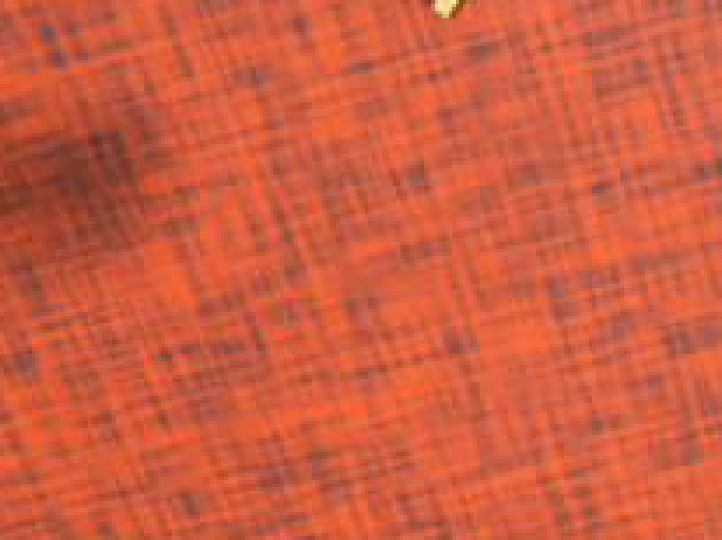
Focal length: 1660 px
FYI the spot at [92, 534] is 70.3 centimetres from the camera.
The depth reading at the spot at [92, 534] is 70.3 centimetres.
